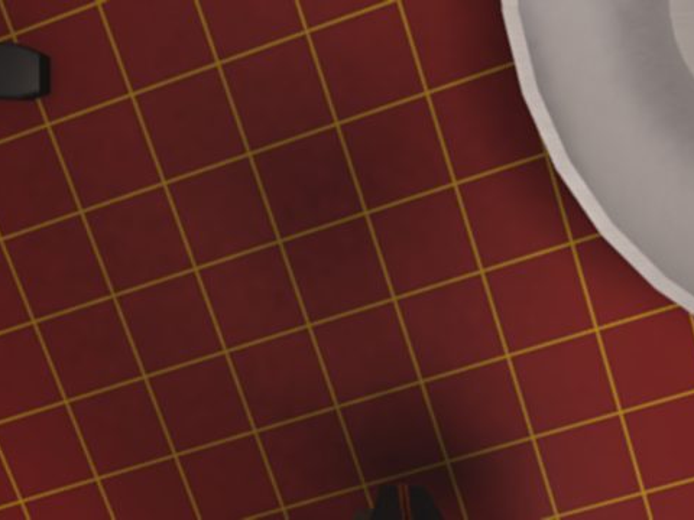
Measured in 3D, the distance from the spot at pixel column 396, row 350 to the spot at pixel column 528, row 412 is 4.5 cm.
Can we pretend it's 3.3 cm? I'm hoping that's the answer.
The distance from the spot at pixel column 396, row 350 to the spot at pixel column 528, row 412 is 4.5 cm.
